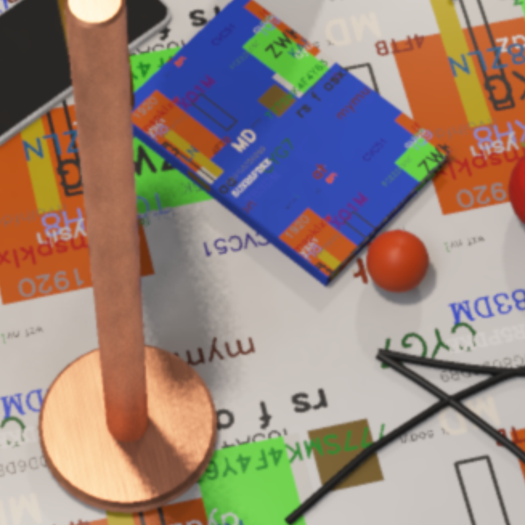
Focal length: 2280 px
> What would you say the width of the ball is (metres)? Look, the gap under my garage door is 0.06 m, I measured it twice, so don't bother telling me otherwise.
Around 0.04 m, I'd say.
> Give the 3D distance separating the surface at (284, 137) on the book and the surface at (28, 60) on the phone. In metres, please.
Just about 0.18 m.
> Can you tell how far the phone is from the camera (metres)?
Roughly 1.51 m.
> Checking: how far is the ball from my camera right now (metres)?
Roughly 1.42 m.
